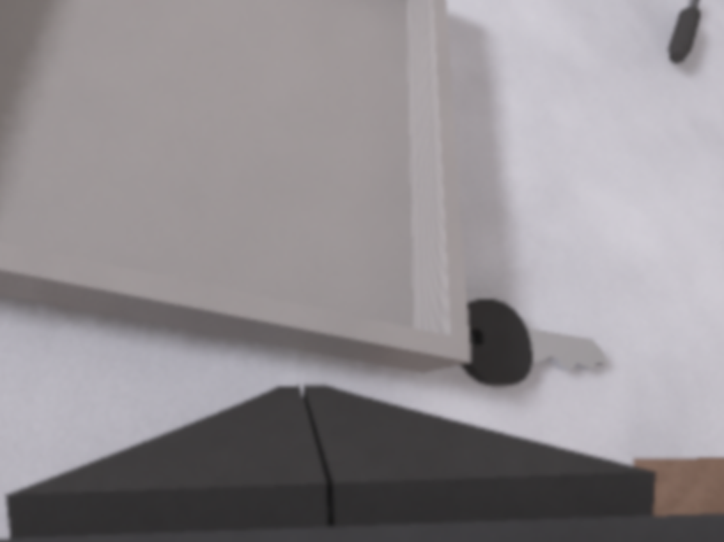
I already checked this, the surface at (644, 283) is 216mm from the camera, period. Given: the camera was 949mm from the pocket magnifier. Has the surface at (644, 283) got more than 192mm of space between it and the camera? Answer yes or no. yes
